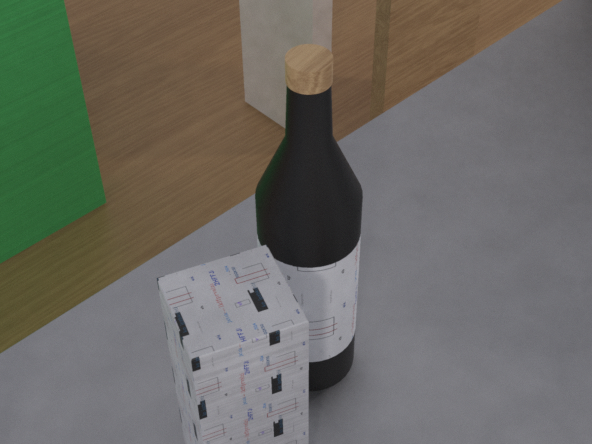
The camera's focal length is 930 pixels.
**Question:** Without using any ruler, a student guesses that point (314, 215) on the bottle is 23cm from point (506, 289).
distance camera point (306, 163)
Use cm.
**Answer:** 61.3

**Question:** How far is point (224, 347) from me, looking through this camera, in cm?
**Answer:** 54.9

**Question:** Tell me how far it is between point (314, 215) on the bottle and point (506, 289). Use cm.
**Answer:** 28.3

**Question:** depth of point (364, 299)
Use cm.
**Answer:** 83.2

